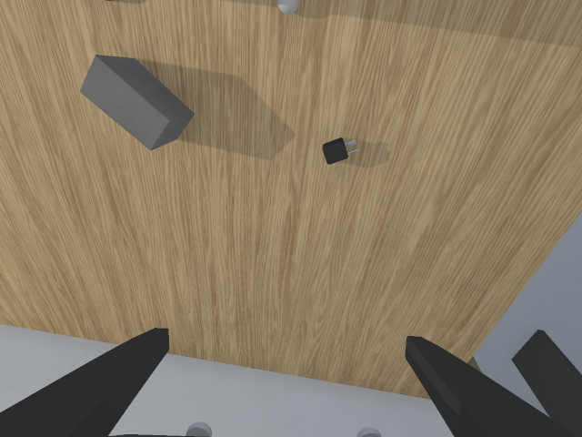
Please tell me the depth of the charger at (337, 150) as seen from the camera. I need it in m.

0.34

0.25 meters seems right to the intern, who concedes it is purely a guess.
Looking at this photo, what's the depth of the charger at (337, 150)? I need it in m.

0.34

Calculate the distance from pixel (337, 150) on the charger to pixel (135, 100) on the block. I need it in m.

0.25

